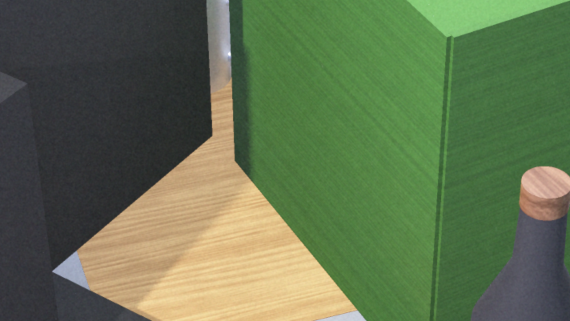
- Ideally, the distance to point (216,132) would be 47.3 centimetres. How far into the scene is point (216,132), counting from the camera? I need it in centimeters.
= 149.4
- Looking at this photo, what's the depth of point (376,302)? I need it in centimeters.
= 127
